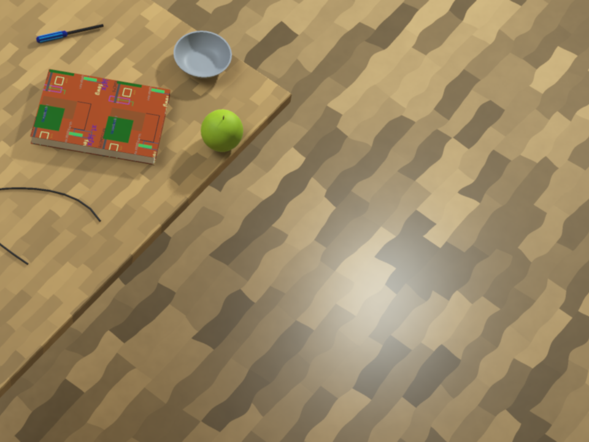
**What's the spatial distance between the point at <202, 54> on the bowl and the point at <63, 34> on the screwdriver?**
approx. 0.27 m

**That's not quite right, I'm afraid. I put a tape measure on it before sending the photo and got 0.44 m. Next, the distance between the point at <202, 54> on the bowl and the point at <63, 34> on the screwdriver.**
0.44 m

